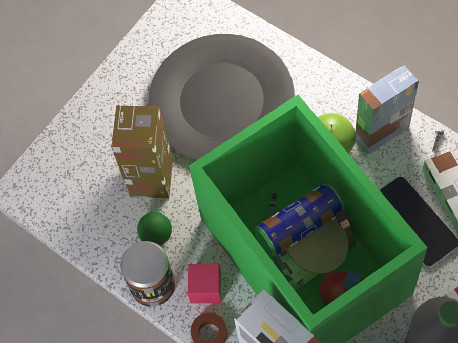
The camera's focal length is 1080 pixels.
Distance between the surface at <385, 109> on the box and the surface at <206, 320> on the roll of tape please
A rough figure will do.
43 cm
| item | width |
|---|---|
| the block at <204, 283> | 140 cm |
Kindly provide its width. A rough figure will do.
140 cm can't be right. It looks like about 5 cm.
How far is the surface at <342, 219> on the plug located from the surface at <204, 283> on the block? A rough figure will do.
25 cm
